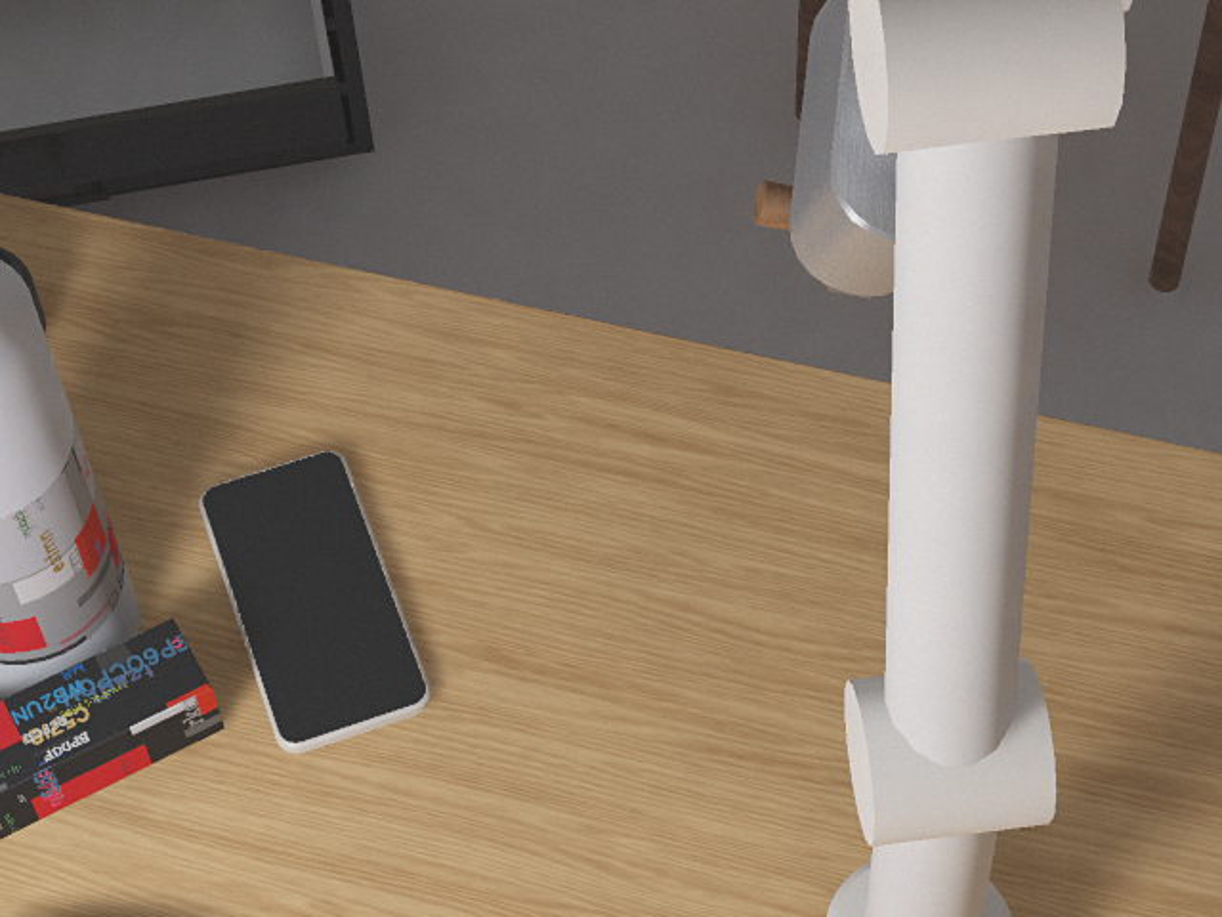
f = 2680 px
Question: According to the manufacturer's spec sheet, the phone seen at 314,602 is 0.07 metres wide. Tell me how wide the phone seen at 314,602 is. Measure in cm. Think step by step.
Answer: True size = 7.0 cm (as stated)
So the width is 7.0 cm.
